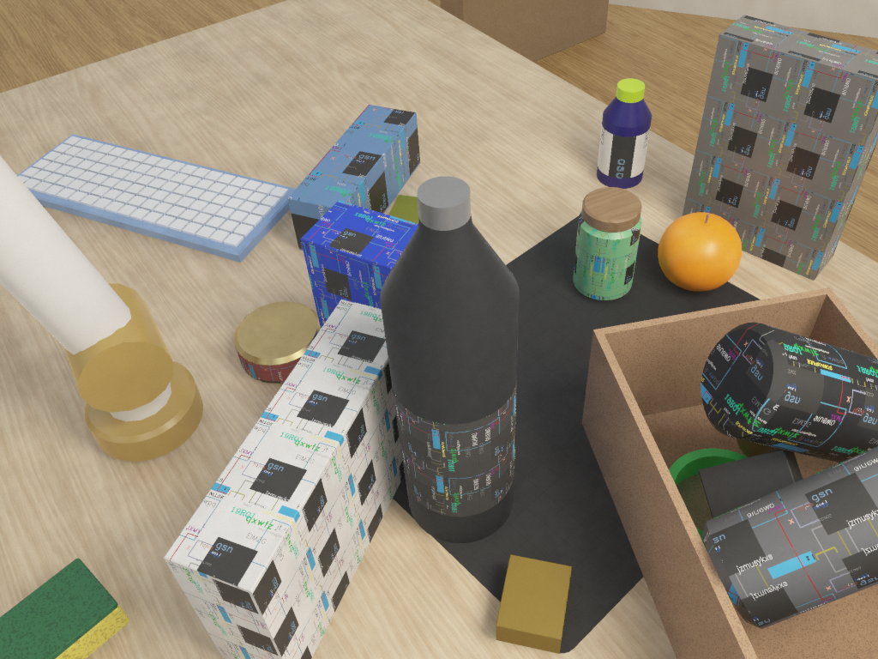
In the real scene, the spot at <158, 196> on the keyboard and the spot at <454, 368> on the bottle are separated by 61.7 cm, point to point.
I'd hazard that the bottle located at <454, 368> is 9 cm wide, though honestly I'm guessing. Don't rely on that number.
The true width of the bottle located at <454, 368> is 8.3 cm.
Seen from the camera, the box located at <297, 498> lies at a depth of 50.9 cm.
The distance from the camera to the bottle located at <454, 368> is 49.6 cm.
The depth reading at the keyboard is 97.2 cm.
